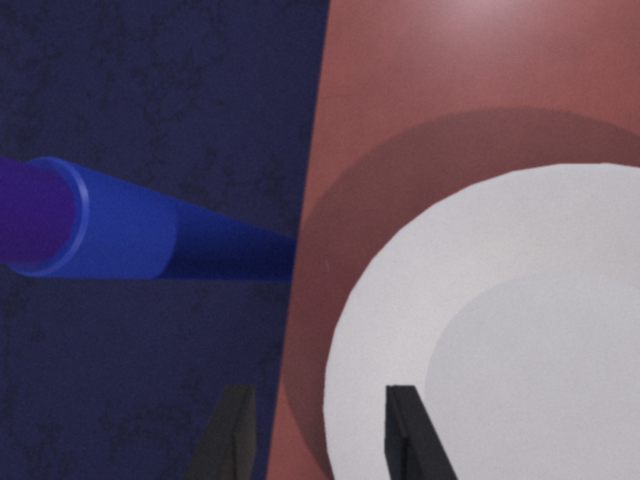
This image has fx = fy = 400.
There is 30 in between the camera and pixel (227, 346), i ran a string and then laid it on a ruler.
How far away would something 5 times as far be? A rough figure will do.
150 in
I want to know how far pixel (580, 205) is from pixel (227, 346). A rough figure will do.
27 in
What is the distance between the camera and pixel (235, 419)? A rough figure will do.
3 in
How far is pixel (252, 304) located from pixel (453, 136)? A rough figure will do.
25 in
